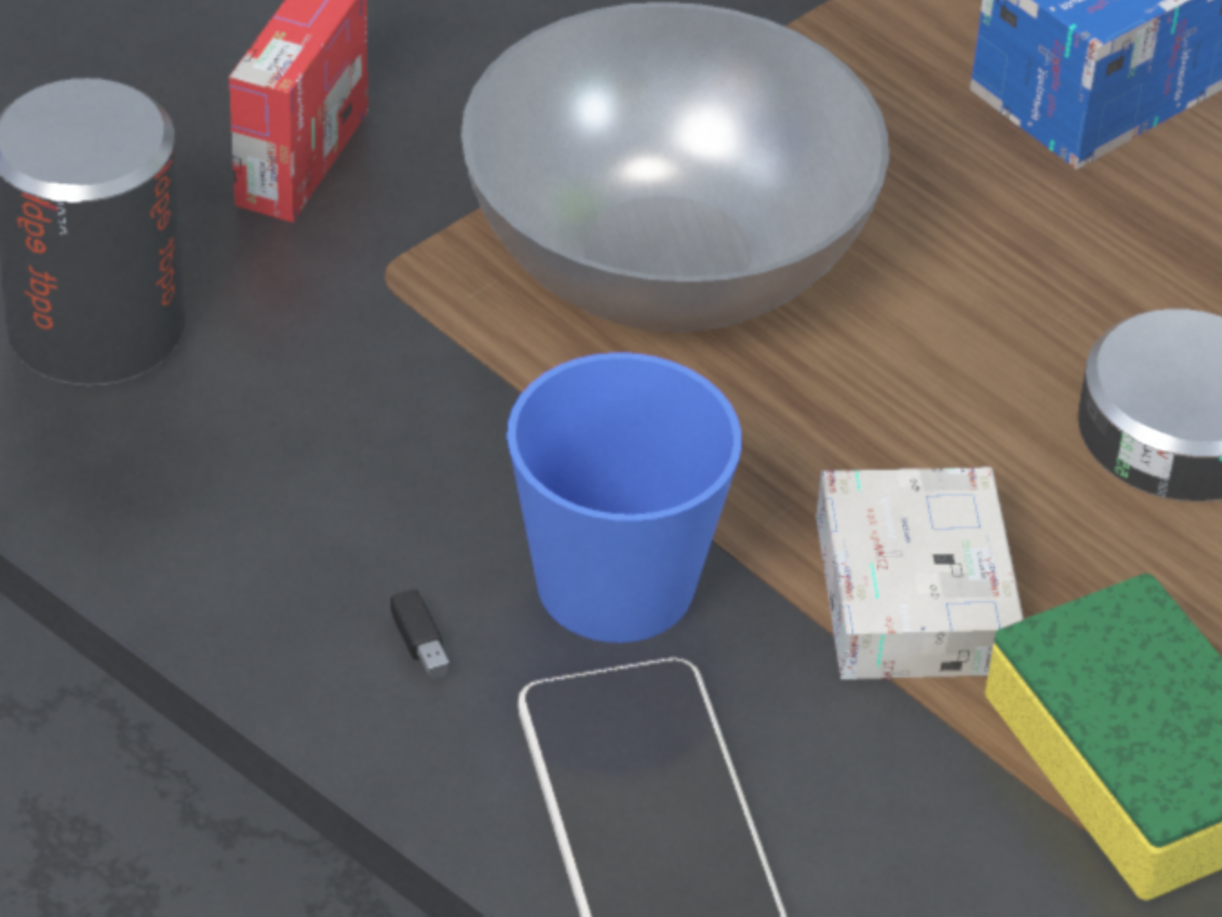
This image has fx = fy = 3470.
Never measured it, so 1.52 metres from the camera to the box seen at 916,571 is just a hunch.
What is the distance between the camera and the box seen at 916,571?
Around 1.34 metres.
